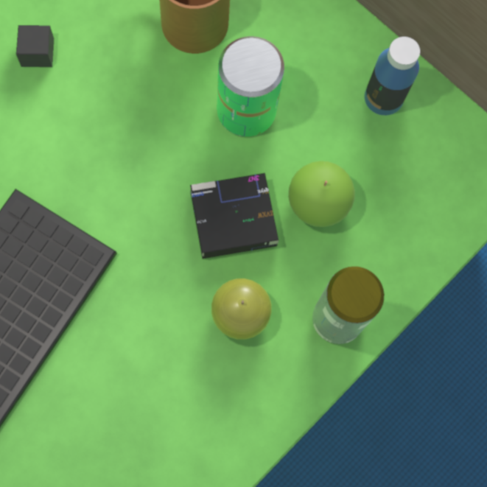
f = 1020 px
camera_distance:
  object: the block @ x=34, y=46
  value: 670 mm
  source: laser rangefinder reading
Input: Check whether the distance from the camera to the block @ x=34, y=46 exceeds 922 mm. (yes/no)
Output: no
